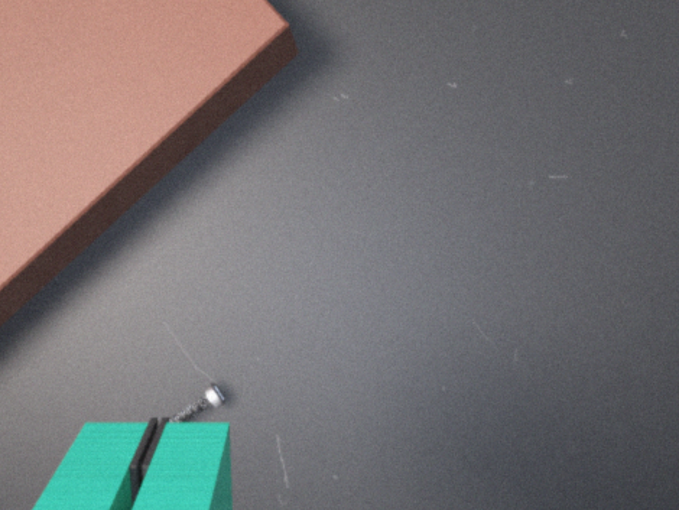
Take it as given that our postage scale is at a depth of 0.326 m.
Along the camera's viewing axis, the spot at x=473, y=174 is 0.236 m out.
